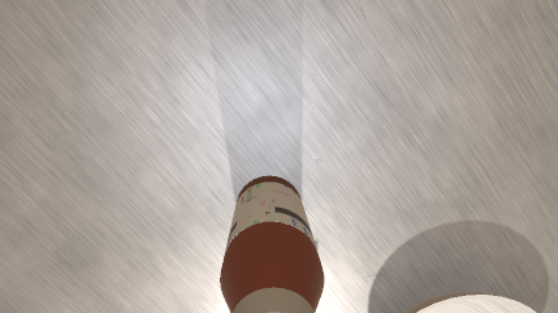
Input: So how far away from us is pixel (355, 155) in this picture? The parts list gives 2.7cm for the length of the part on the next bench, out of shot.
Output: ~22.5cm
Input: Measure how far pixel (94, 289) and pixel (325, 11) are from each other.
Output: ~24.7cm
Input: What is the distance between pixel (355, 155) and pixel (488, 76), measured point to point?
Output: ~9cm
